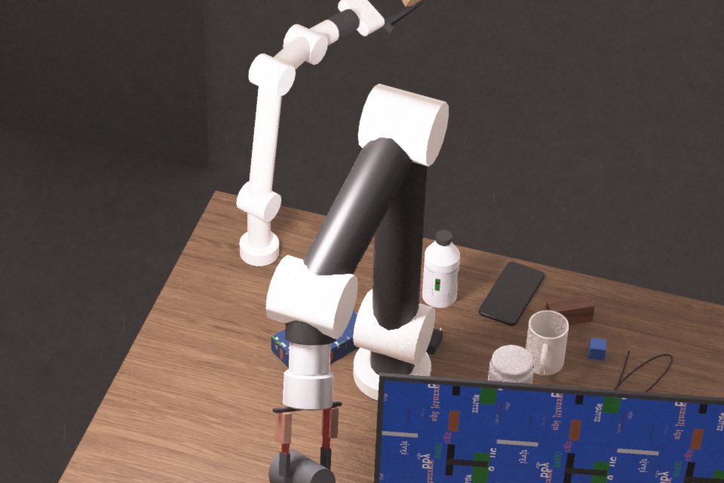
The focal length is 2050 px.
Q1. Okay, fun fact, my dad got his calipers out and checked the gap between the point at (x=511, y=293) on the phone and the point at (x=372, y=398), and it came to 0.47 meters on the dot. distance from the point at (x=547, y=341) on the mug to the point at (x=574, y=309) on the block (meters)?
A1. 0.19 meters

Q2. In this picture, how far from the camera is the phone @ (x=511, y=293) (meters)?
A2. 4.83 meters

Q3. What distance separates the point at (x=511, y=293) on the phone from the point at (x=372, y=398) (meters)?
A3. 0.47 meters

